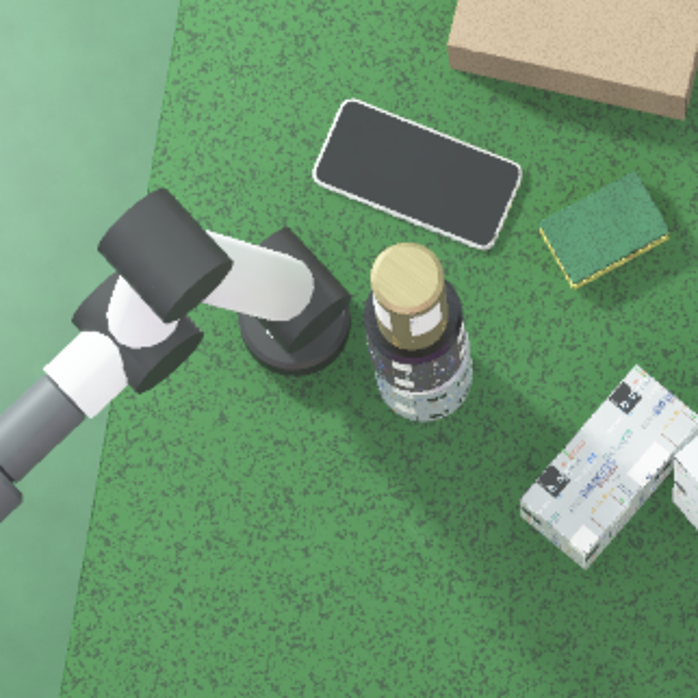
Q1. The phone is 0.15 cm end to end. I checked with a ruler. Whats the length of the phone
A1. 0.15 cm can't be right. It looks like about 0.15 m.

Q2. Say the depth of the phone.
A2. 5.56 m

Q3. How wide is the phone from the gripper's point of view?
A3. 0.07 m

